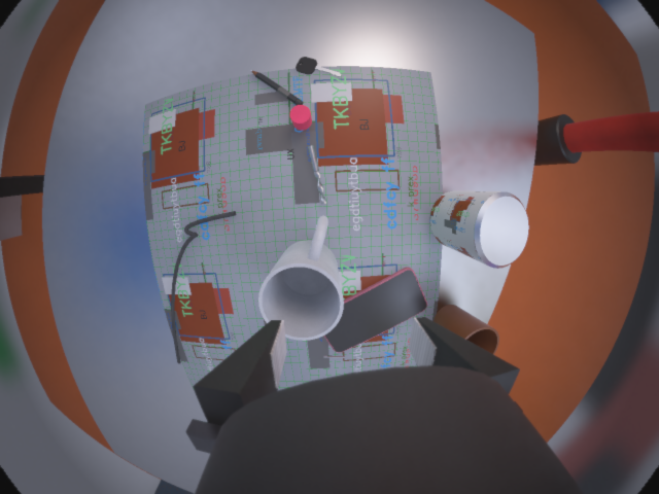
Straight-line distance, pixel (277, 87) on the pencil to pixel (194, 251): 0.24 m.
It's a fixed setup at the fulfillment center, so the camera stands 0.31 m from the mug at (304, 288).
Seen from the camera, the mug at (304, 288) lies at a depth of 0.31 m.
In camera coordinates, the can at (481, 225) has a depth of 0.19 m.
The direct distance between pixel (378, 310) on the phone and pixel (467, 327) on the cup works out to 0.12 m.
